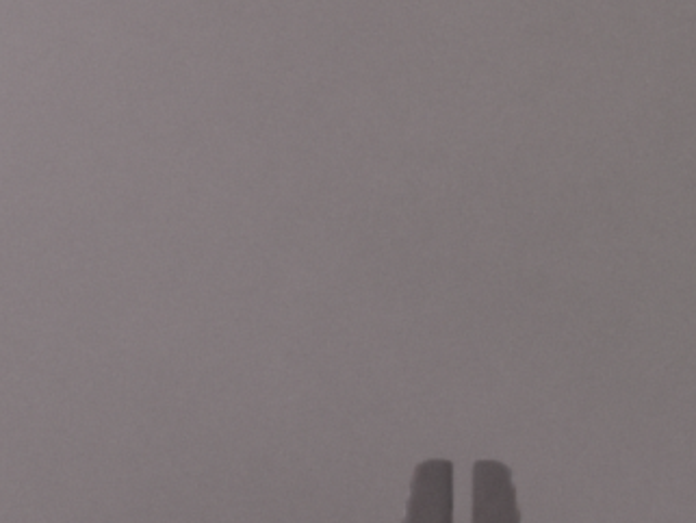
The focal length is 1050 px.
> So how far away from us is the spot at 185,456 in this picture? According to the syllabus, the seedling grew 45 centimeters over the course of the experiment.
23.7 centimeters
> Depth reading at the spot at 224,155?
20.4 centimeters
